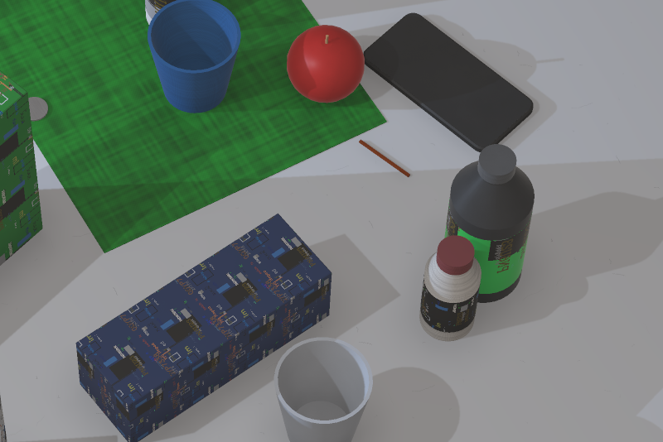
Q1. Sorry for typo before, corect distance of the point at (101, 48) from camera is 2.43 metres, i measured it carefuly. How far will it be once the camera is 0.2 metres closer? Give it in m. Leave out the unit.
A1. 2.23

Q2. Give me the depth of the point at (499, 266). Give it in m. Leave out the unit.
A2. 2.26

